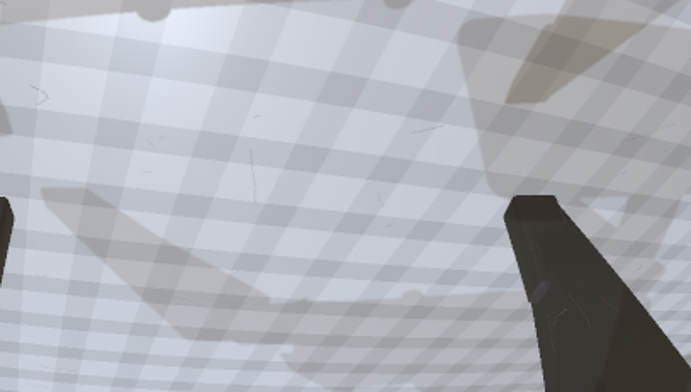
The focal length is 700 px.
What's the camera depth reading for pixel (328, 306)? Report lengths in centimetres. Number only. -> 18.8
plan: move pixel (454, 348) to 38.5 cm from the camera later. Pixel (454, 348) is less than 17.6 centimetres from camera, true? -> no
